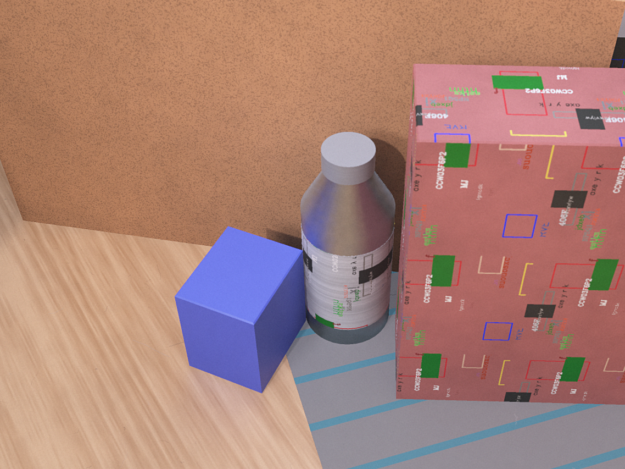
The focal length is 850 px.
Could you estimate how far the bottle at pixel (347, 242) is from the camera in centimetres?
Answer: About 47.8 cm
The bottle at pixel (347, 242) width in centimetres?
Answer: About 5.3 cm
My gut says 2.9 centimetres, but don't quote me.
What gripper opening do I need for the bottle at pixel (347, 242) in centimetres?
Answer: About 5.3 cm
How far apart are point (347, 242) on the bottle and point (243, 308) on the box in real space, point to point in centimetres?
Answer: About 6.9 cm
